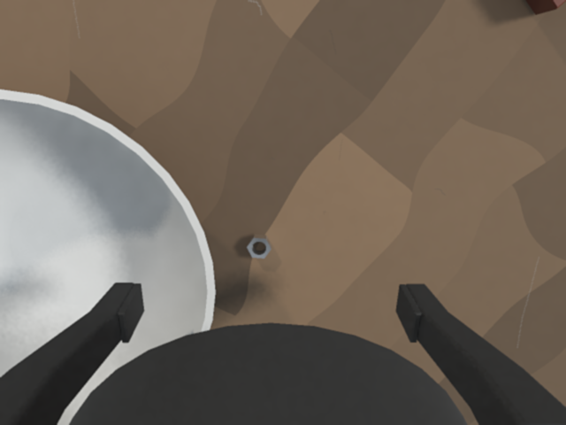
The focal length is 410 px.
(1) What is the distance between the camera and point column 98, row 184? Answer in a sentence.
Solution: Point column 98, row 184 has a depth from the camera of 7.1 in.
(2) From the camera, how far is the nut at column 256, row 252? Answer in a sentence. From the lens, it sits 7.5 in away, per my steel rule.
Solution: The distance between the lens and the nut at column 256, row 252 is 7.5 in.
